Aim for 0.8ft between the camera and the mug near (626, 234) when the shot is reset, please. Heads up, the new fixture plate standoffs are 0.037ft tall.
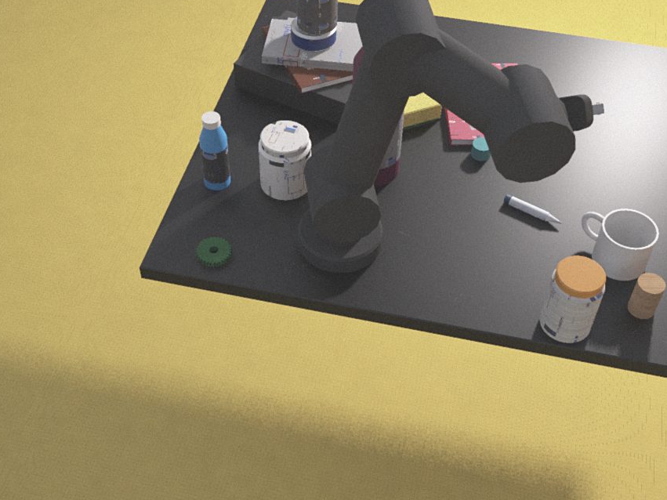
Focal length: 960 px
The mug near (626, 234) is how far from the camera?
5.1ft

